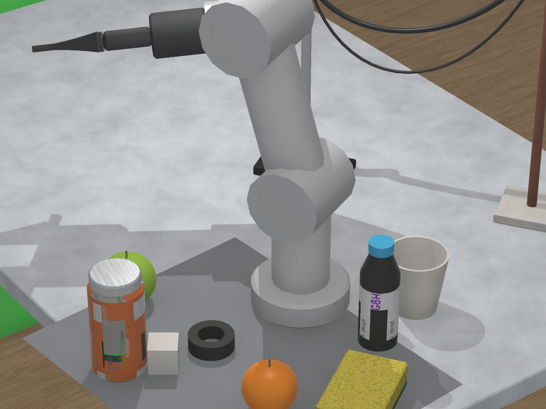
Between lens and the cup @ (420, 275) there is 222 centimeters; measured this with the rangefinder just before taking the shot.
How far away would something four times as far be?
888 centimeters
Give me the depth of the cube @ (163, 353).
216 centimeters
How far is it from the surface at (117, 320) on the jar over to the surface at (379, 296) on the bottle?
31 centimeters
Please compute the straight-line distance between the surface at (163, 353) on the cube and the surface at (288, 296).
18 centimeters
